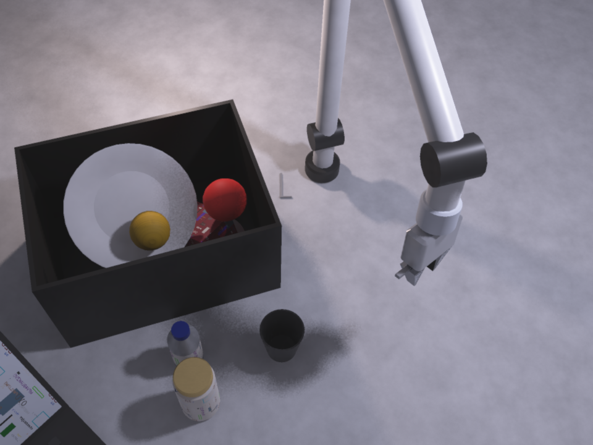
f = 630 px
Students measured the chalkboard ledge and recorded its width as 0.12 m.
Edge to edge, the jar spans 0.064 m.
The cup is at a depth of 1.169 m.
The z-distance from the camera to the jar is 0.977 m.
